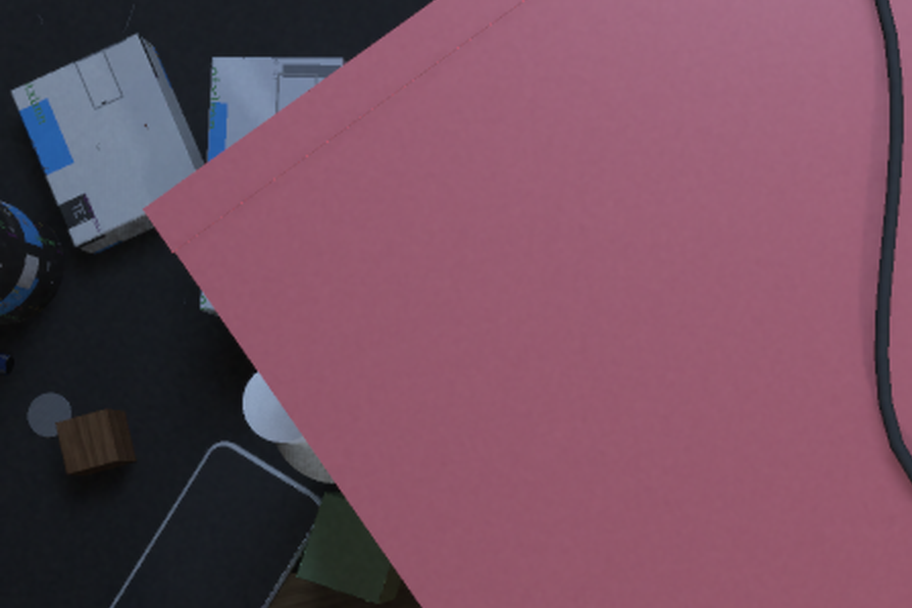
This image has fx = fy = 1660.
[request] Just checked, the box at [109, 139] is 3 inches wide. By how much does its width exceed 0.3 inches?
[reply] 2.7 inches
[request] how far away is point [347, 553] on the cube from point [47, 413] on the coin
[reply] approx. 7.4 inches
